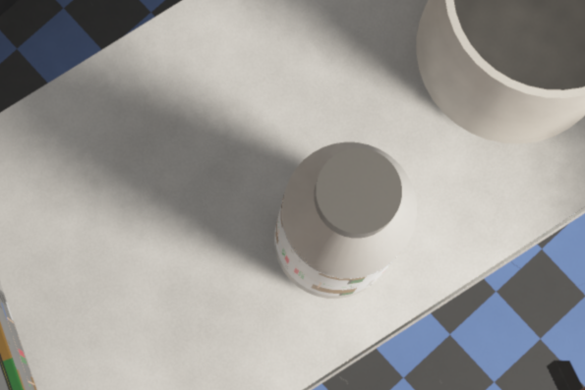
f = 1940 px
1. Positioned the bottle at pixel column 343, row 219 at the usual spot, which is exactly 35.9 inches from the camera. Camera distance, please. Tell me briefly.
35.9 inches from the camera.
